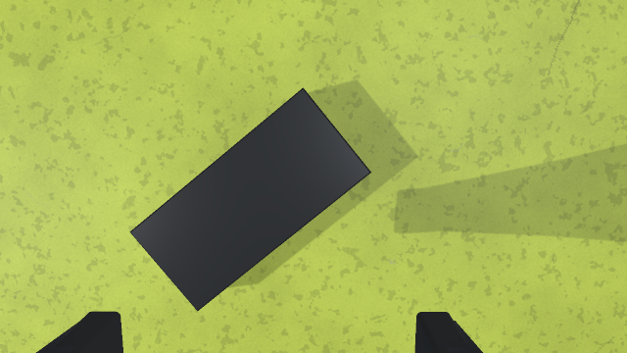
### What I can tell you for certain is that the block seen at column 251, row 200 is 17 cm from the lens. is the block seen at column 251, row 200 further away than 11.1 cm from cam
yes

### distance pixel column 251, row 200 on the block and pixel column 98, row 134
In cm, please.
7.8

